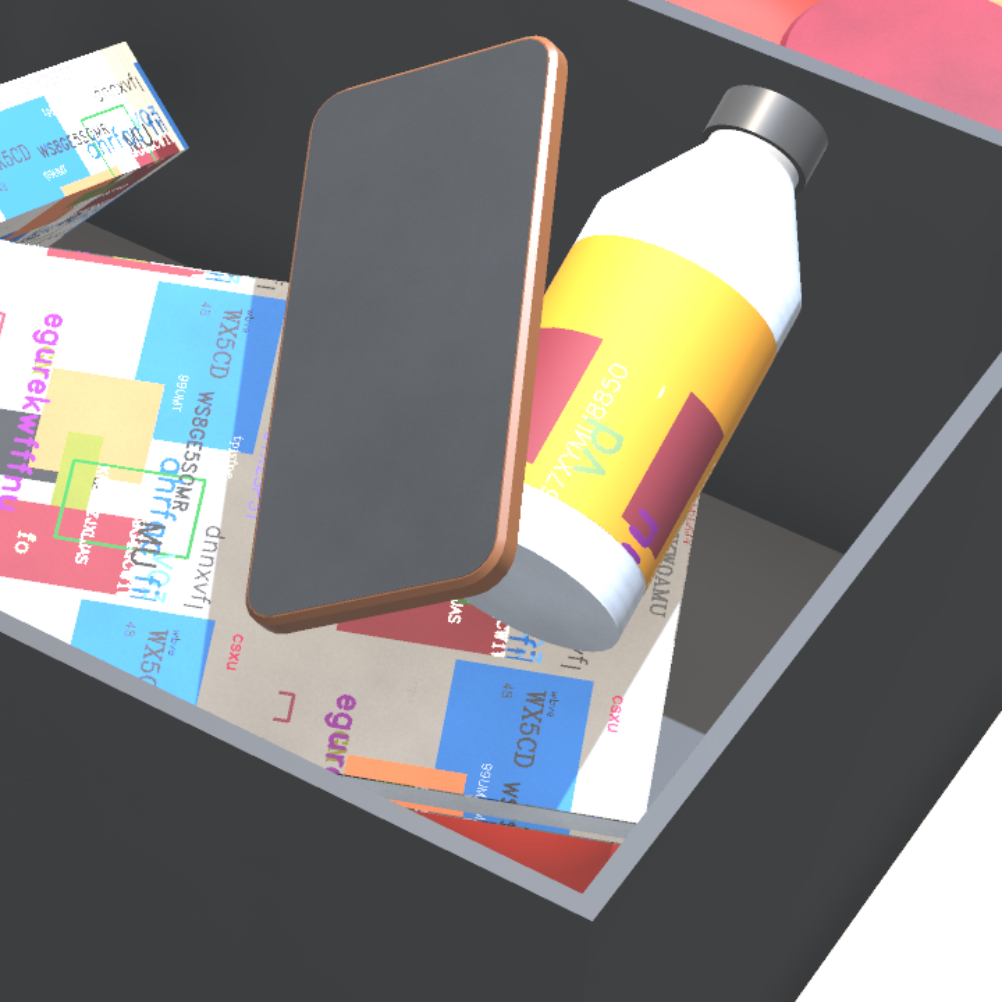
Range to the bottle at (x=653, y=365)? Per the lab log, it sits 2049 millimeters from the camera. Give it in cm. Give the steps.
Depth ~ 204.9 cm (your figure)
No estimate is needed, so the answer is 204.9 cm.
